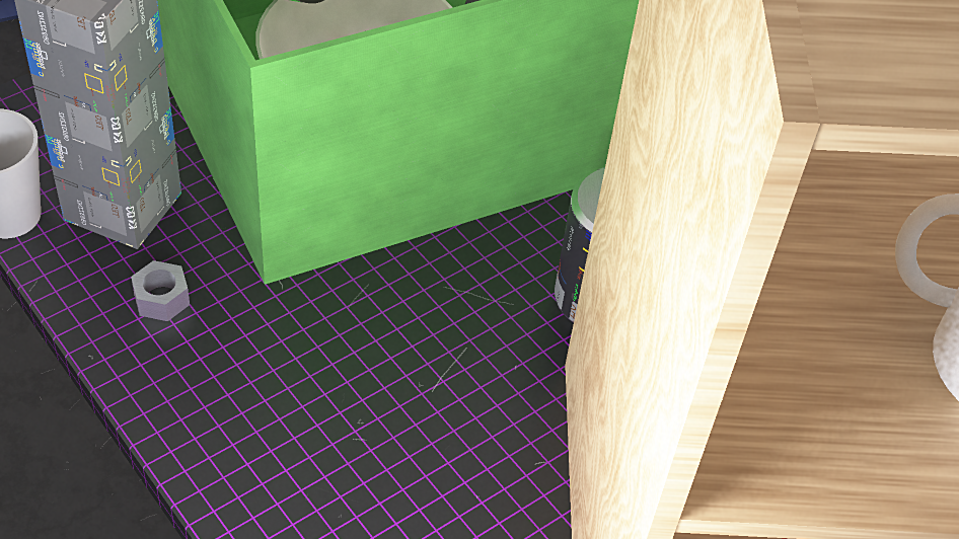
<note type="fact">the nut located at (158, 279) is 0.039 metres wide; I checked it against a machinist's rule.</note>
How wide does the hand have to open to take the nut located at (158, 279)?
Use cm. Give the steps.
Physical span = 3.9 cm, as given
No estimate is needed, so the answer is 3.9 cm.
